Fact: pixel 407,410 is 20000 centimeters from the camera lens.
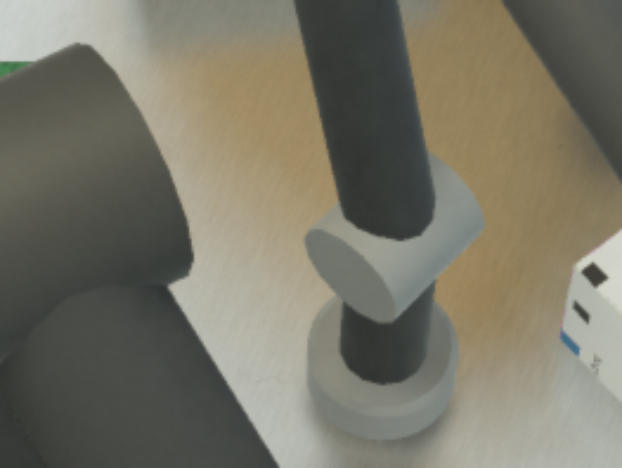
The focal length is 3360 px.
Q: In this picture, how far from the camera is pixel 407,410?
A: I think there's been a mix-up: it looks like 167 centimeters, not 20000 centimeters.
